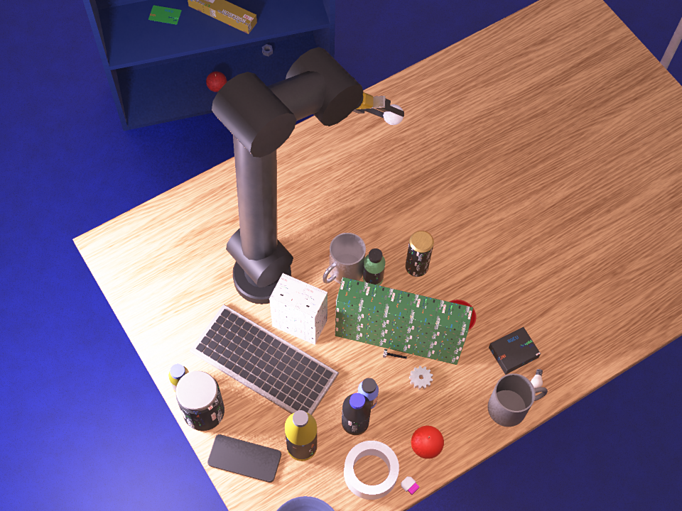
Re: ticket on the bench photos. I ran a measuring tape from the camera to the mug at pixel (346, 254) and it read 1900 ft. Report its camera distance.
I think there's been a mix-up: it looks like 8 ft, not 1900 ft.
